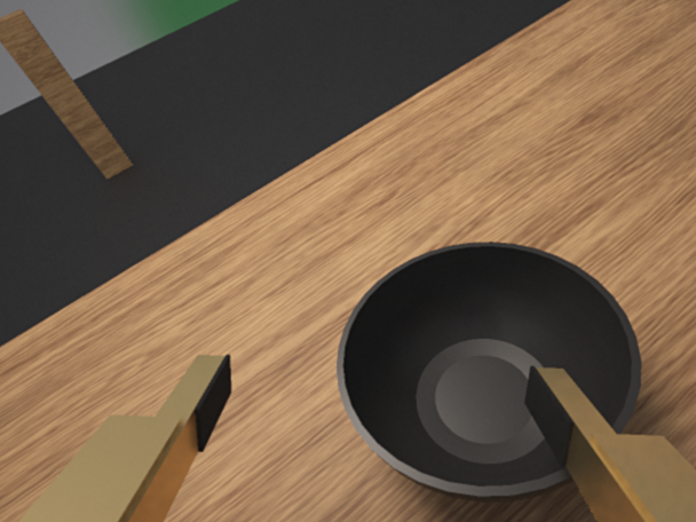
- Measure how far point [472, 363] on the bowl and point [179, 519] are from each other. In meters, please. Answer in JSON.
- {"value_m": 0.161}
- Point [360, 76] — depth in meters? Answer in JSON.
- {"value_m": 2.274}
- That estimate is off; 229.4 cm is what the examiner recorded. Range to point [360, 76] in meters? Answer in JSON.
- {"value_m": 2.294}
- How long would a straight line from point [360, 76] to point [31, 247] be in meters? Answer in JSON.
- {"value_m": 1.678}
